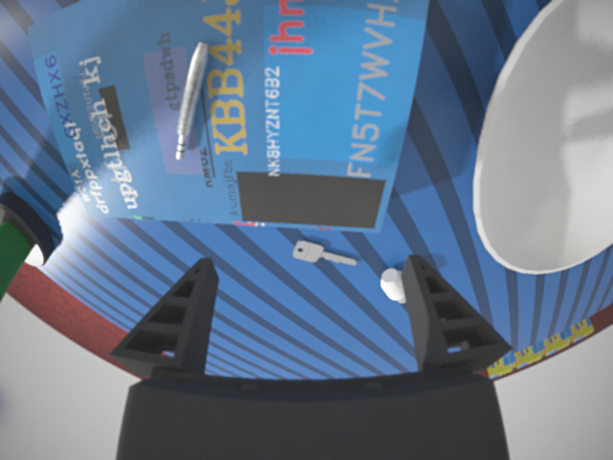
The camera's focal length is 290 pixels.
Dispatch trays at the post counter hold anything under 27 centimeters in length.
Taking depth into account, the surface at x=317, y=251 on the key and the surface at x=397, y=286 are 6 centimeters apart.
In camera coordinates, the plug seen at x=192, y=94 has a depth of 10 centimeters.
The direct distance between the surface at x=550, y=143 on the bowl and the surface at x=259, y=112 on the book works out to 17 centimeters.
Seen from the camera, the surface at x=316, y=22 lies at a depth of 8 centimeters.
